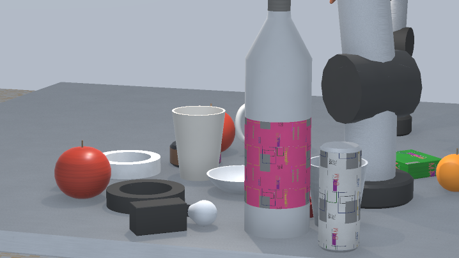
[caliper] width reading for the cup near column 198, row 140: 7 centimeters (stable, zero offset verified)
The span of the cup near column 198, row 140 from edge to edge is 7 centimeters.
